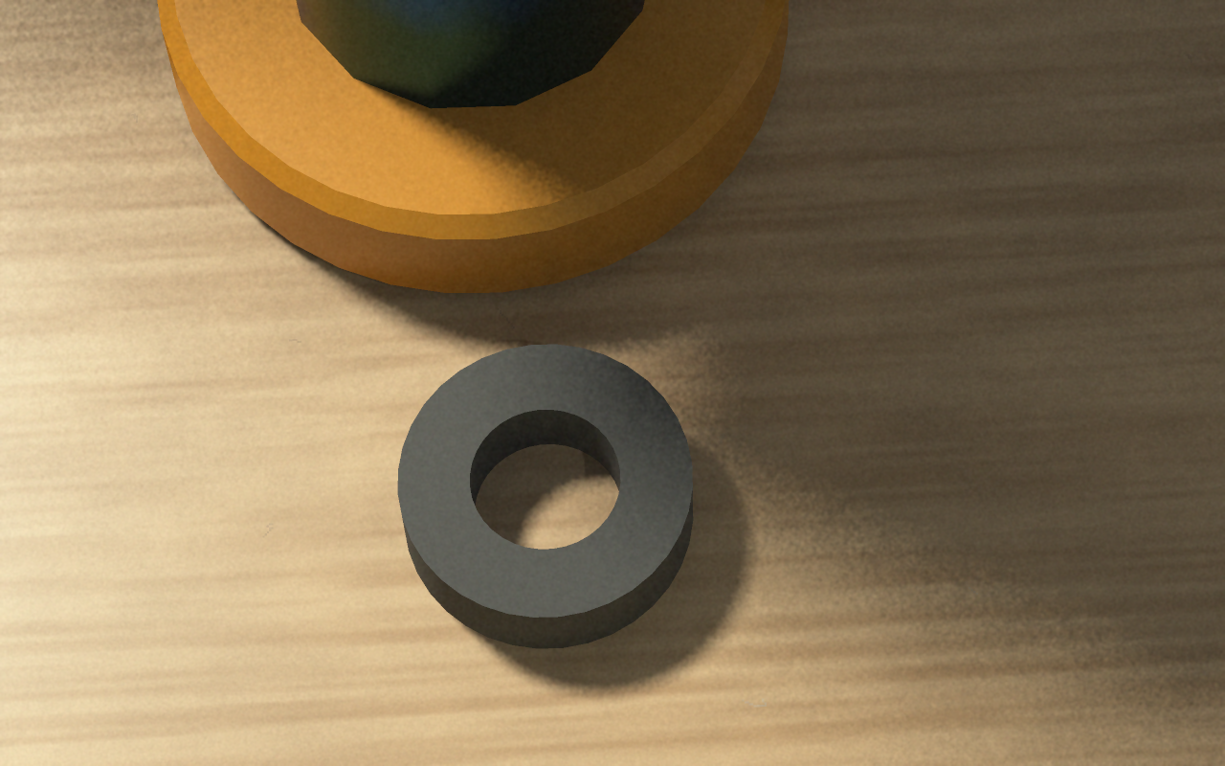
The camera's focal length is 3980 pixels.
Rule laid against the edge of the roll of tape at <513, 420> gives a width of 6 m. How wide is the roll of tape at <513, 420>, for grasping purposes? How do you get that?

6 m can't be right, so I'll go by the picture.
Depth: about 84.1 cm
Opposite edges: (398, 496), (692, 496)
Span in the image = 692 - 398 = 294 px
True span = depth * span in the image / focal length = 84.1 * 294 / 3980 = 6.2 cm
